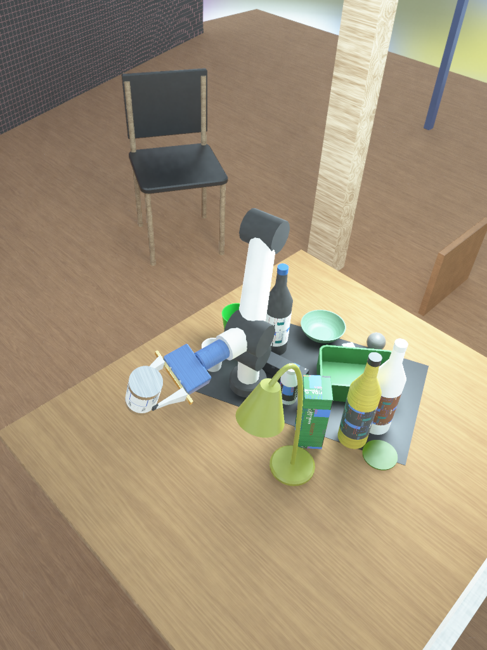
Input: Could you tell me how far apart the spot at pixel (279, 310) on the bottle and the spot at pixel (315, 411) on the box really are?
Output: Going straight from the spot at pixel (279, 310) on the bottle to the spot at pixel (315, 411) on the box covers 33 cm.
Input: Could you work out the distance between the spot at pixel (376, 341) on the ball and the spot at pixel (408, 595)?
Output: The segment joining the spot at pixel (376, 341) on the ball and the spot at pixel (408, 595) has a length of 71 cm.
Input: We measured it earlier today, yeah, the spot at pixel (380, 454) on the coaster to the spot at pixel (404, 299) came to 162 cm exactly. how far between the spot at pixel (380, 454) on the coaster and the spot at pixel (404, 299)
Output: The distance from the spot at pixel (380, 454) on the coaster to the spot at pixel (404, 299) is 162 cm.
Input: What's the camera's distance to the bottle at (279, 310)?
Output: Measured from the camera, the bottle at (279, 310) is 156 cm away.
